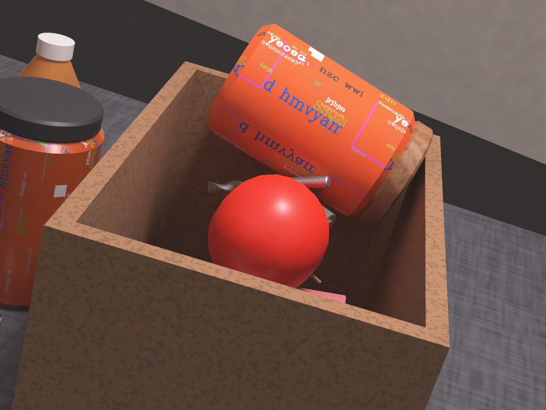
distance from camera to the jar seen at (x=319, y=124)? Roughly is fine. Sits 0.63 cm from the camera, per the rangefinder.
0.63 cm can't be right. It looks like about 0.63 metres.
